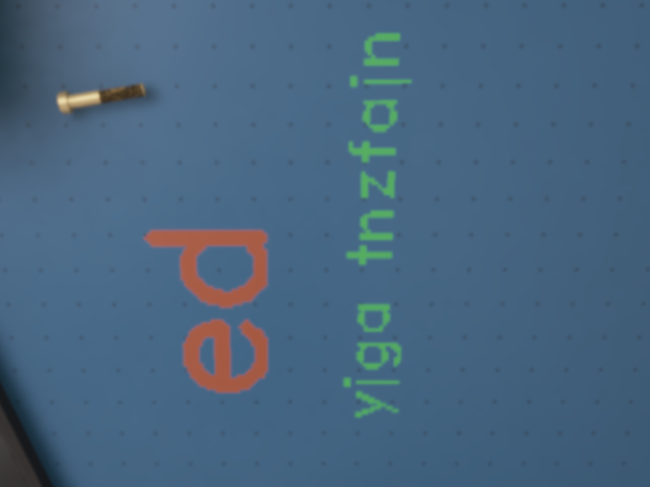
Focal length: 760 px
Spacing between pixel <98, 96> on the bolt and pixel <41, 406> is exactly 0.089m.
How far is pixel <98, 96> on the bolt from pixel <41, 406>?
0.089m

